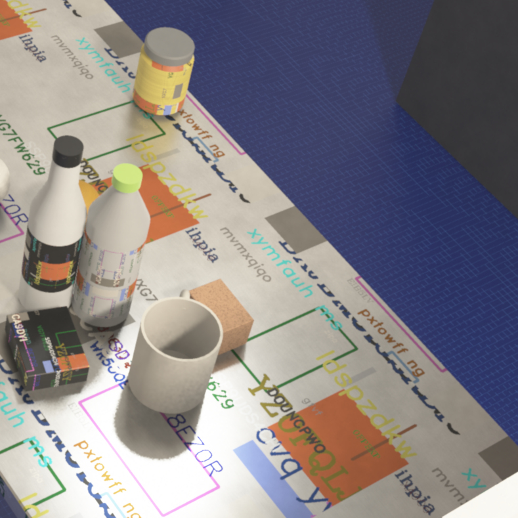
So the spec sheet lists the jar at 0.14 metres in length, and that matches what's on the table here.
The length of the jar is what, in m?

0.14 metres

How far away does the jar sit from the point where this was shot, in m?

2.14 metres

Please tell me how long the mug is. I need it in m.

0.15 metres

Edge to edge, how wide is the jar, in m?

0.08 metres

